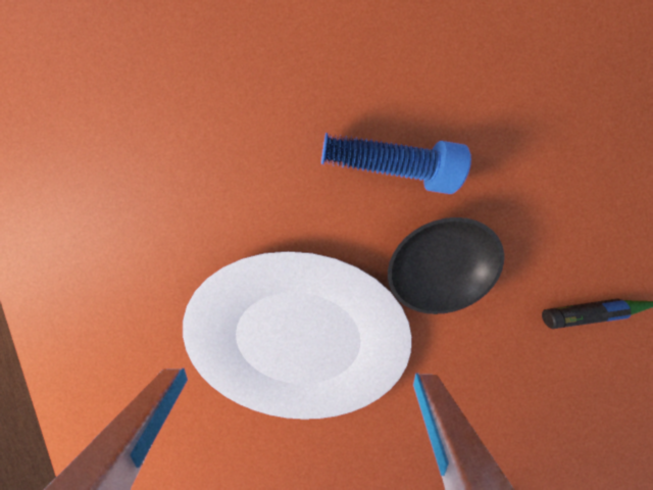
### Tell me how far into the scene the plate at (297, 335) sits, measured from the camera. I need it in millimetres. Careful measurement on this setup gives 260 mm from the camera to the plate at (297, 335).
260 mm

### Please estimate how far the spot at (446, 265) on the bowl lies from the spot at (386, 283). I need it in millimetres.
approx. 51 mm

